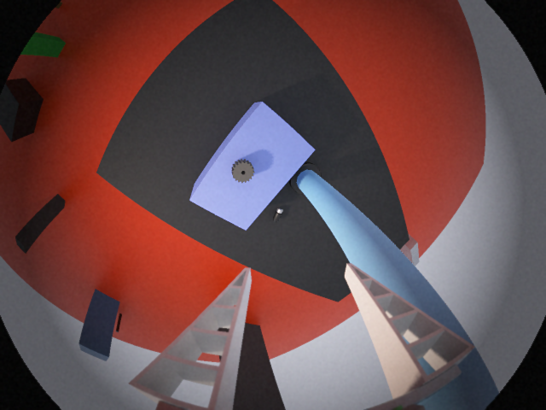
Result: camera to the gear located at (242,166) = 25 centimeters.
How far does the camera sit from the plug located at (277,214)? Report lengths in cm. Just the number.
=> 39.7
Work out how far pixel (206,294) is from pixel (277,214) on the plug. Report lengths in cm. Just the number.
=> 134
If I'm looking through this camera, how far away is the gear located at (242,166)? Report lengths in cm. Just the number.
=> 25
